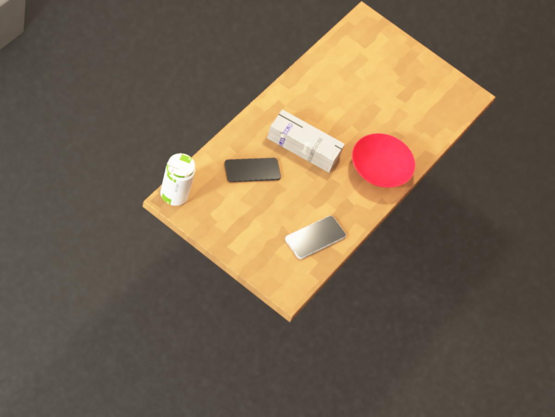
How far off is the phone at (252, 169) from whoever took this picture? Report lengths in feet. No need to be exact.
12
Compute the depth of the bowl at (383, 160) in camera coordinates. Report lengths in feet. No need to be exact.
13
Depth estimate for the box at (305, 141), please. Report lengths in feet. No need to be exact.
12
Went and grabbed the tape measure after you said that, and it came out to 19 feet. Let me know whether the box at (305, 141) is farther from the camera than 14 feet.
yes
